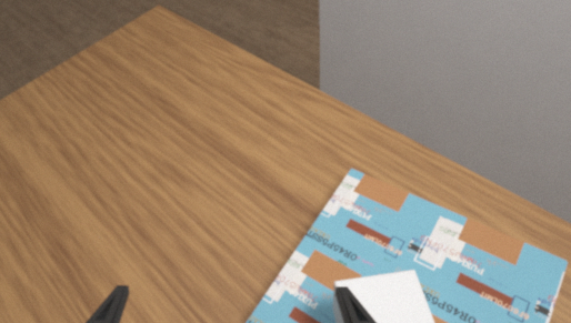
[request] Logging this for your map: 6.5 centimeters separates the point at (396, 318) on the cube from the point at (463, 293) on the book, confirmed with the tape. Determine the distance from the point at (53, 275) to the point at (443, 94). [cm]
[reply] 61.1 centimeters
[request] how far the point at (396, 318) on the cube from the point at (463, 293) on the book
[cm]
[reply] 6.5 centimeters
